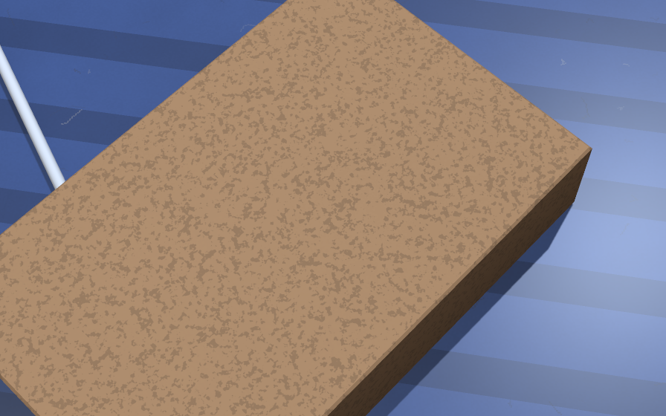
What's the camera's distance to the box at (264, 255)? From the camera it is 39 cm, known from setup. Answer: 39 cm
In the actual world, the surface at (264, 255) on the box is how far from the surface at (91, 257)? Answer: 6.2 cm
